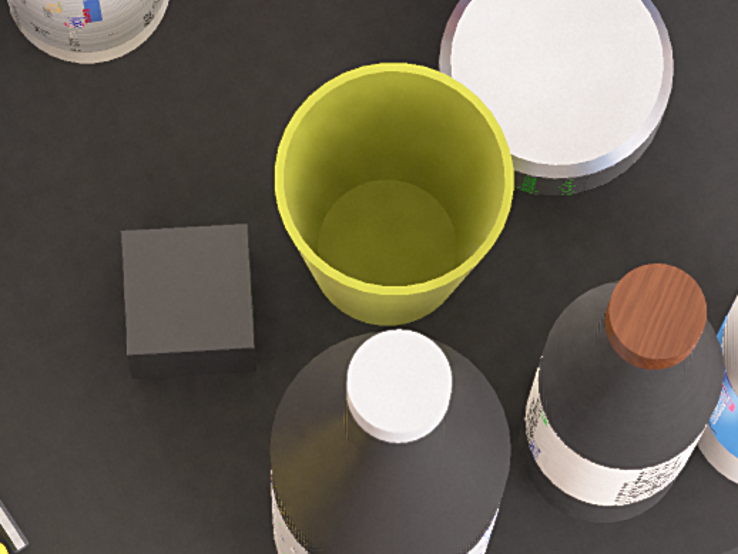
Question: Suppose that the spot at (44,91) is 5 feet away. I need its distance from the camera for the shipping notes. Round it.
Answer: No need to estimate: it's 5 feet.

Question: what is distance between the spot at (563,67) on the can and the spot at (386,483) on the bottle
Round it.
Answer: It comes to 1 foot.

